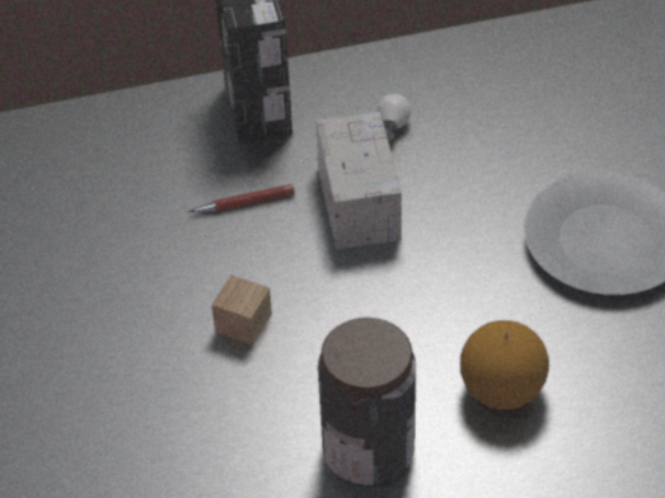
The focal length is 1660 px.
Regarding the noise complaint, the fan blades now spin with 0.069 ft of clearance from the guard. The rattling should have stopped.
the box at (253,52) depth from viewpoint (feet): 6
